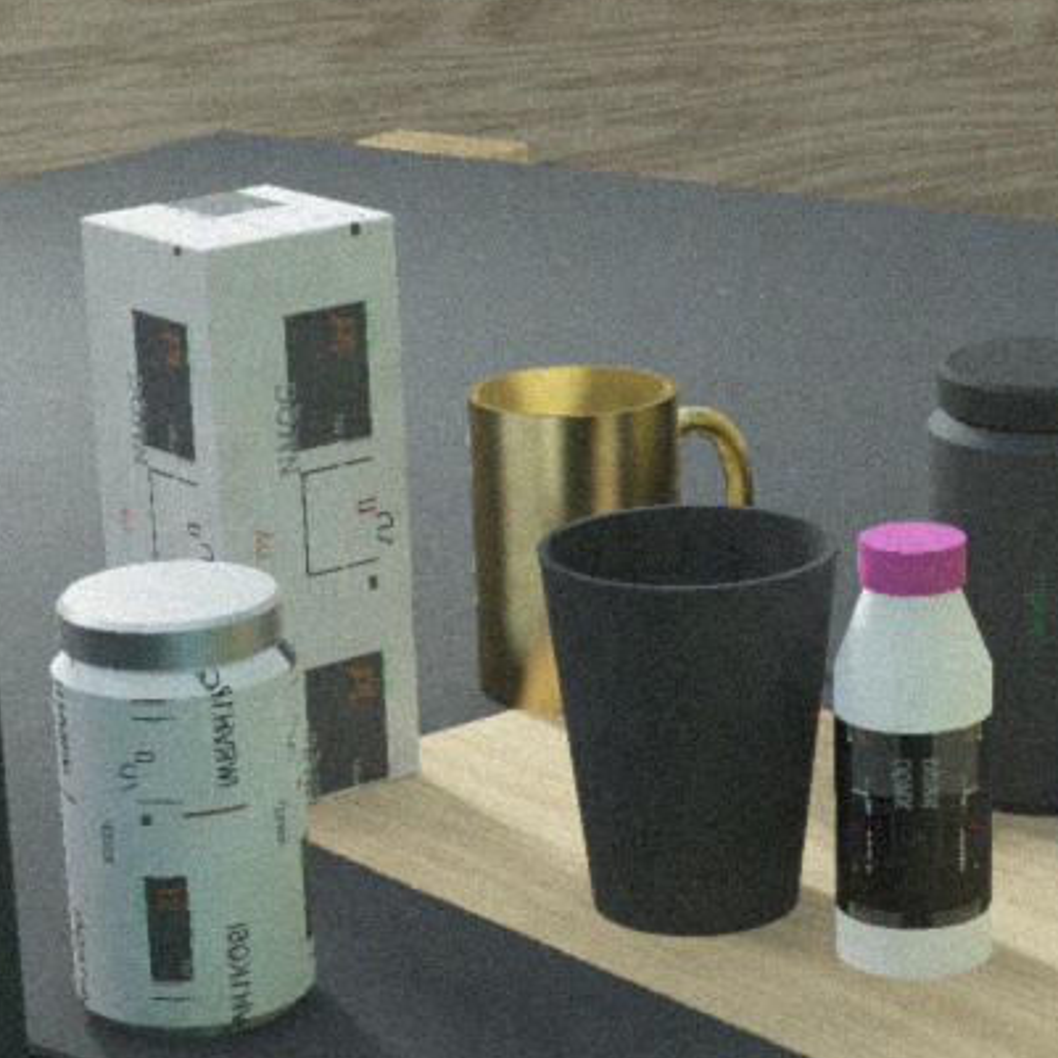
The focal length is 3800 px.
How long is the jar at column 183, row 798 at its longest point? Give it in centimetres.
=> 13.3
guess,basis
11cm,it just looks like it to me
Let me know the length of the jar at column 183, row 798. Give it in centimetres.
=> 13.3
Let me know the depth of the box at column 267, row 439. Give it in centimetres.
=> 119.6
